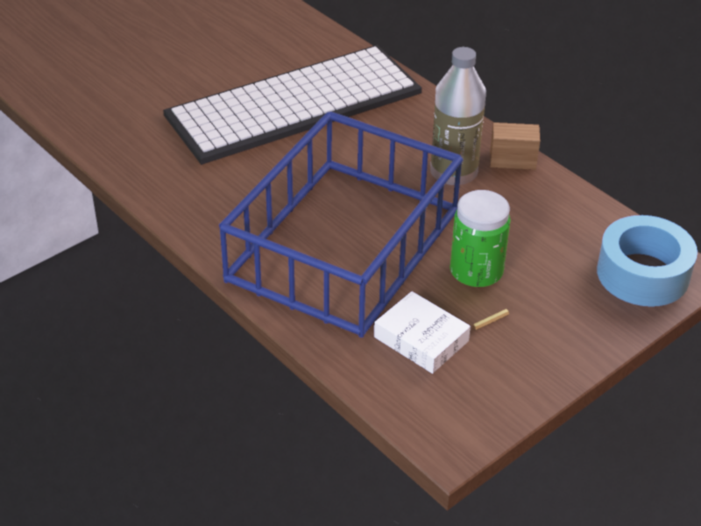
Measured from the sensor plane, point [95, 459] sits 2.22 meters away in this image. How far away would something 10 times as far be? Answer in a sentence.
Going by the figure you gave, it's 22.2 meters.
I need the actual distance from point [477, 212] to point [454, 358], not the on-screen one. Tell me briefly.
Straight line: 0.18 meters.
